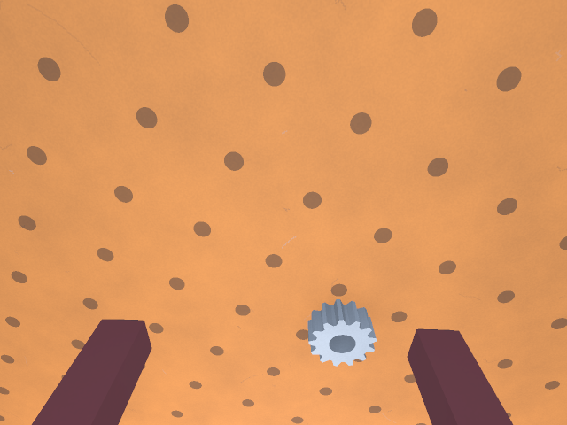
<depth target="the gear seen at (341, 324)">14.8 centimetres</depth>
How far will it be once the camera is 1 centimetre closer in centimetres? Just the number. 13.8
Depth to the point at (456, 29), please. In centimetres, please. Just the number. 10.3
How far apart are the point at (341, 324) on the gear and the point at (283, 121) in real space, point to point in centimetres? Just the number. 9.7
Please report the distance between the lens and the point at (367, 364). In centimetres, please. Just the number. 18.1
